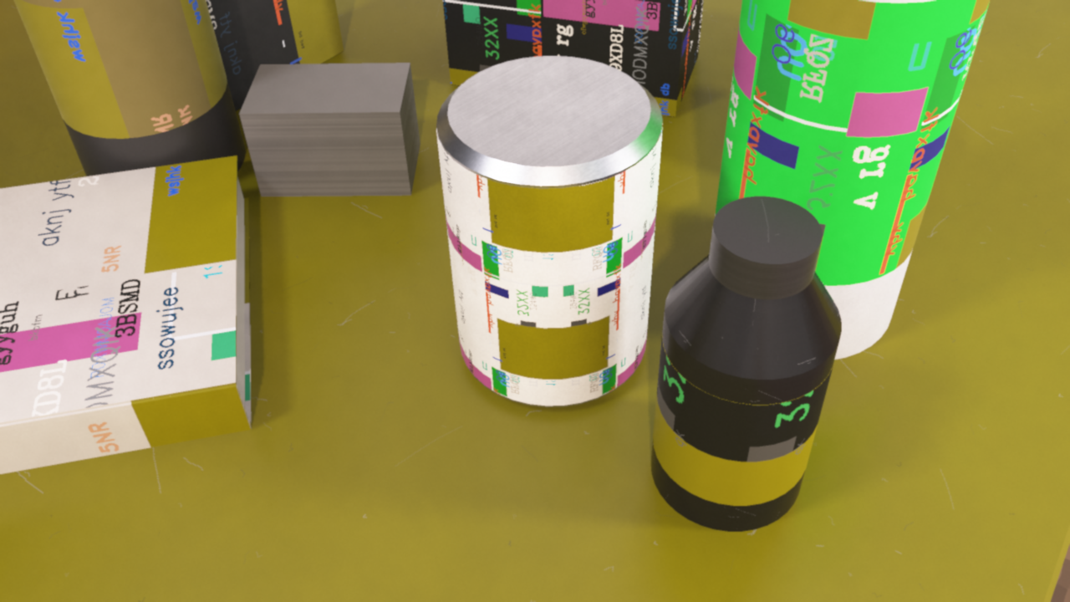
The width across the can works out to 7 centimetres.
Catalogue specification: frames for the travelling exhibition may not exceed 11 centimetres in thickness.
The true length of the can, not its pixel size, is 13 centimetres.
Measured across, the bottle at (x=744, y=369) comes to 5 centimetres.
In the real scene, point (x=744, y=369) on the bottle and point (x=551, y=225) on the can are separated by 7 centimetres, point to point.
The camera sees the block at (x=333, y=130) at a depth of 45 centimetres.
